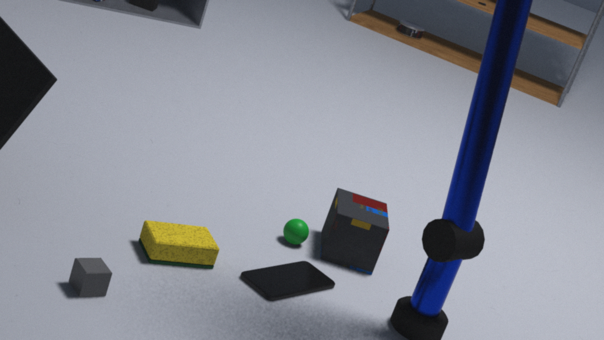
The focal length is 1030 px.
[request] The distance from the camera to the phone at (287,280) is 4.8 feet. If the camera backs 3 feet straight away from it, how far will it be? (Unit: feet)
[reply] 7.8 feet
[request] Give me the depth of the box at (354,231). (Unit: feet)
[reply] roughly 5.1 feet
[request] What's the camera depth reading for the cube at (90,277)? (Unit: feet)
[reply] roughly 4.1 feet
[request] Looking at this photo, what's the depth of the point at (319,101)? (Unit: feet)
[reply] roughly 7.7 feet
